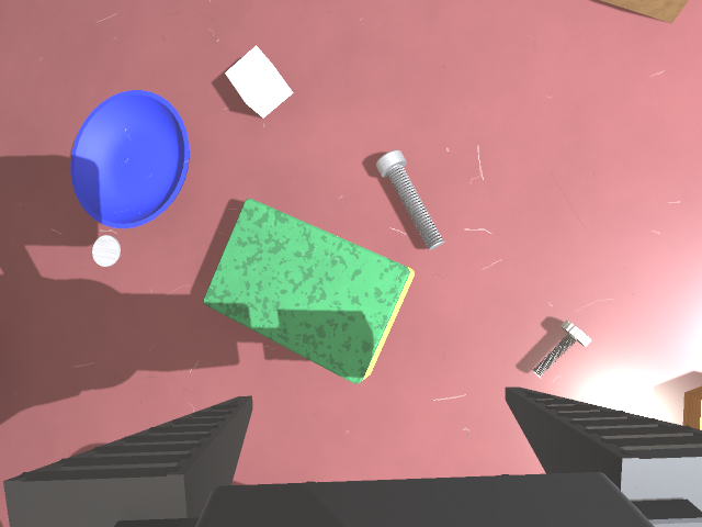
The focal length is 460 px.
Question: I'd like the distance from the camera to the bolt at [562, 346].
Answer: 8.7 inches

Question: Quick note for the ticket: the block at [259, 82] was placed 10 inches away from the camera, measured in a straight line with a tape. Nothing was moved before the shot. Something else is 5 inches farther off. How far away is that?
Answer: 15 inches

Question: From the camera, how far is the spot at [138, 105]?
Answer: 11.3 inches

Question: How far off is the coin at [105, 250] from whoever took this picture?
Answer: 11.8 inches

